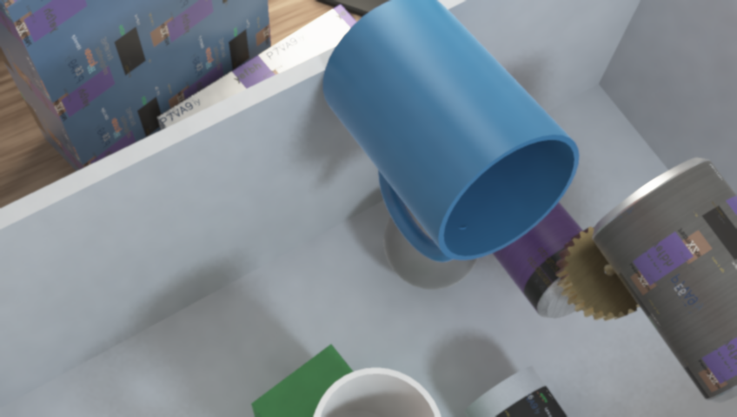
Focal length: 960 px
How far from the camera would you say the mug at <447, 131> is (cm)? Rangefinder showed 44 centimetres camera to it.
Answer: 44 centimetres.
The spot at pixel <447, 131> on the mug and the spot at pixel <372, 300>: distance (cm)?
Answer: 25.7 centimetres.
